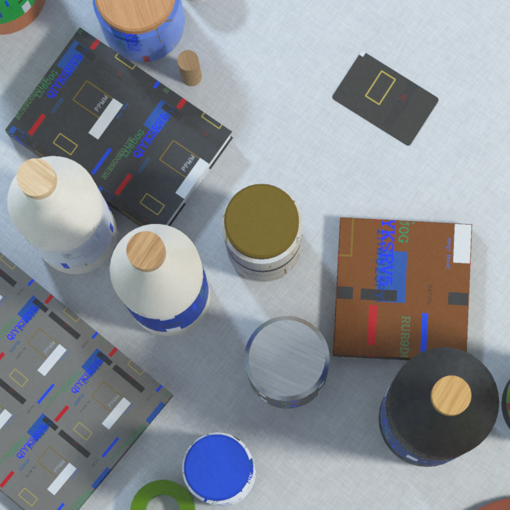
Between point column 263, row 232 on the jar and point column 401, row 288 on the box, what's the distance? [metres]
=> Roughly 0.18 m
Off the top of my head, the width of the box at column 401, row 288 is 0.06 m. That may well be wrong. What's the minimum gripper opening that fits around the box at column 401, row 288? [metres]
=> Roughly 0.12 m
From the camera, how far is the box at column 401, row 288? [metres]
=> Roughly 1.9 m
